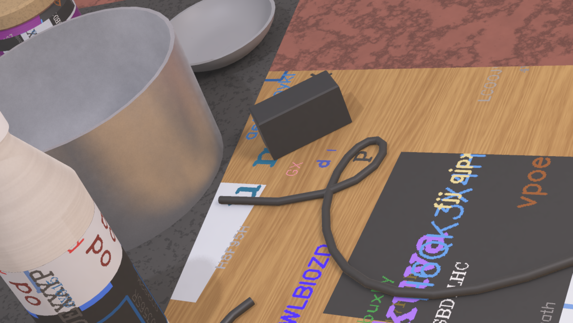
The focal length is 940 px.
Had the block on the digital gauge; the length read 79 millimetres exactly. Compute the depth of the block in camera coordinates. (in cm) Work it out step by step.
Real size ≈ 7.9 cm, as given
Edges: (260, 134), (342, 94)
Apparent size = √((342 − 260)² + (134 − 94)²) = 91 px
Depth = focal length × real size ÷ apparent size = 940 × 7.9 ÷ 91 = 81.6 cm
